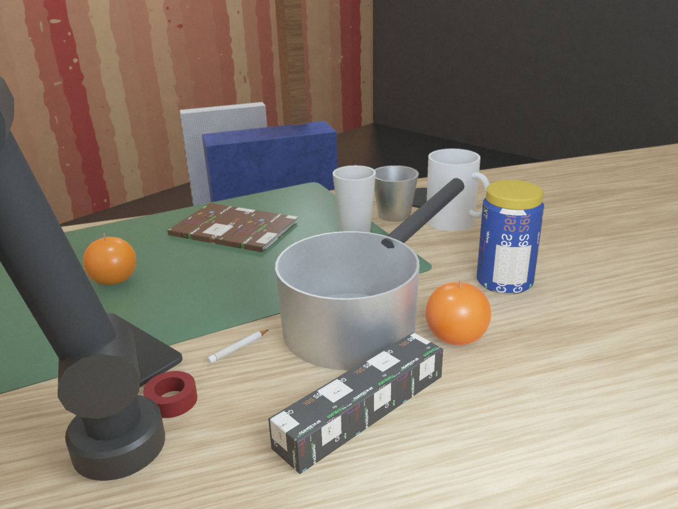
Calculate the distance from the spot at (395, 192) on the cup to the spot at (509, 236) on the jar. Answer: ~27.6 cm
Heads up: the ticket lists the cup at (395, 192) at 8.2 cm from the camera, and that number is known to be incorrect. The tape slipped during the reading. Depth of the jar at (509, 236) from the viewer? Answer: ~79.1 cm
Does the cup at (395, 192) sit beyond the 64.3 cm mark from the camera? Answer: yep
